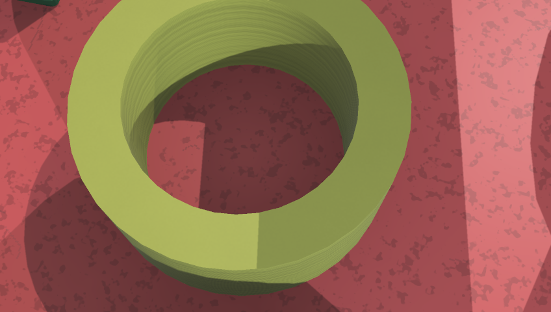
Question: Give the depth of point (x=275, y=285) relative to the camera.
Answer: 23 cm

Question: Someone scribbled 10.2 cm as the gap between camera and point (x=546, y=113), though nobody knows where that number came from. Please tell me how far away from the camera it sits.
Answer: 26.8 cm

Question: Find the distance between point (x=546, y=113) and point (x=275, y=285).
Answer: 12.9 cm

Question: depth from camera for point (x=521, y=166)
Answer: 26 cm

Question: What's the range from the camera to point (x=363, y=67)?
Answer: 22 cm

